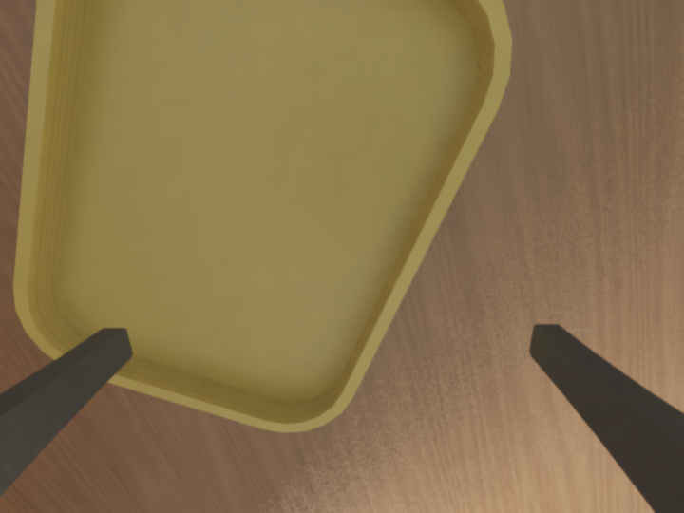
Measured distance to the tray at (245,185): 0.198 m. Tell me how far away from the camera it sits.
0.198 m
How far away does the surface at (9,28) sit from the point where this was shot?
~0.175 m
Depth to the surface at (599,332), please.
~0.233 m
